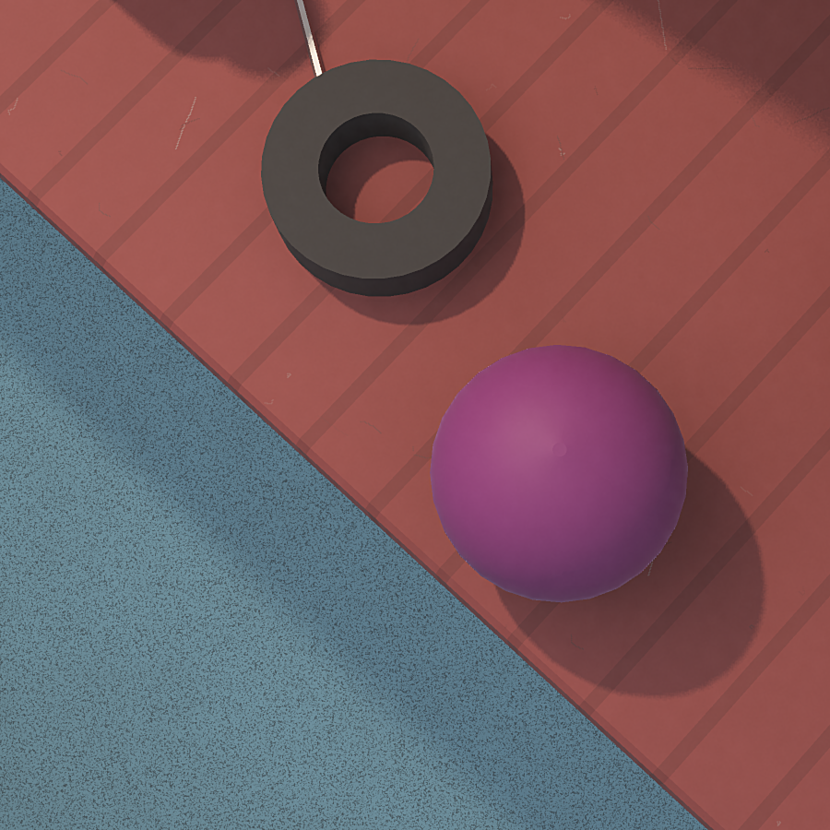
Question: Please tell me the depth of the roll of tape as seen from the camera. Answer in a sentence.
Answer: The camera sees the roll of tape at a depth of 535 mm.

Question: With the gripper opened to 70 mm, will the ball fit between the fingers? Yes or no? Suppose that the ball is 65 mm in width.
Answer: Yes

